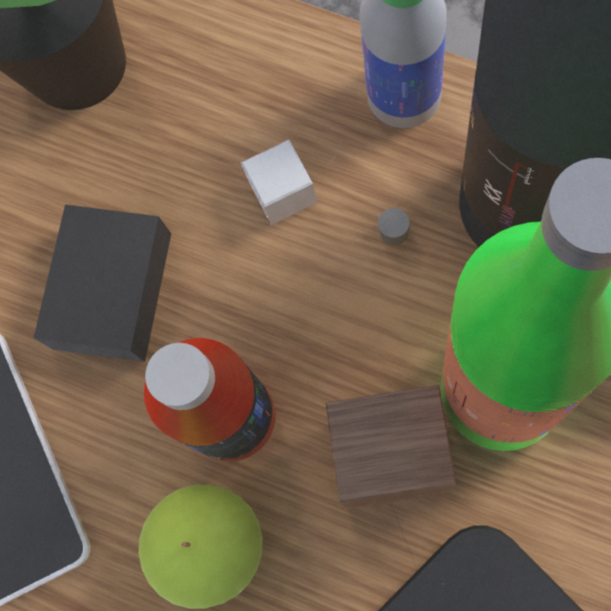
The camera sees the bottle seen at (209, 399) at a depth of 45 cm.
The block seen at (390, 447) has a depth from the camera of 49 cm.
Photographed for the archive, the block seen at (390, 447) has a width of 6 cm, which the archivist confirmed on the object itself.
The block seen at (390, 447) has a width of 6 cm.
